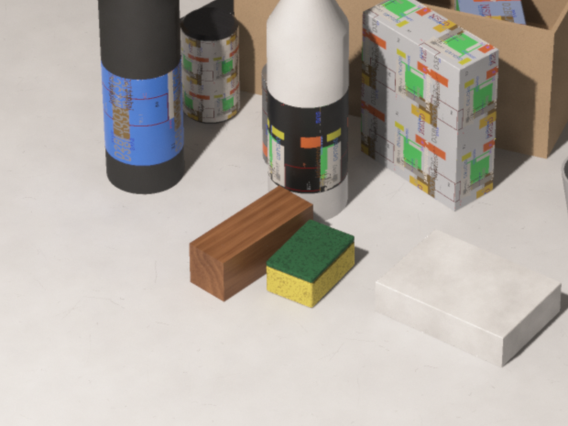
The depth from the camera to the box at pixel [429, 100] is 3.29 metres.
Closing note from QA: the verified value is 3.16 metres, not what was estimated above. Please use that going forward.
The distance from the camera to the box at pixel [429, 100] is 3.16 metres.
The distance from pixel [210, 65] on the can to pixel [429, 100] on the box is 0.27 metres.
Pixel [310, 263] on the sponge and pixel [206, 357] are 0.15 metres apart.
